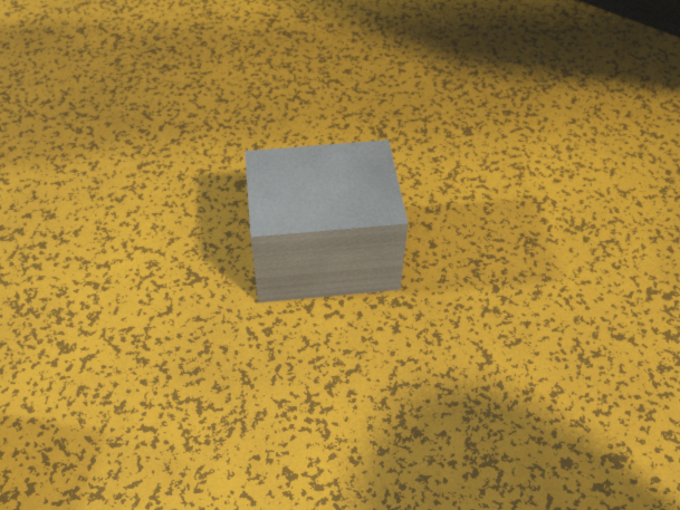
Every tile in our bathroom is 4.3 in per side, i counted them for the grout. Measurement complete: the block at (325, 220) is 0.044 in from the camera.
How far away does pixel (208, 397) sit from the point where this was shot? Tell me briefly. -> I'd say 9.2 in.
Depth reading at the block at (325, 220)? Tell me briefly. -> It looks closer to 9.2 in, so I'd double-check that 0.044 in.
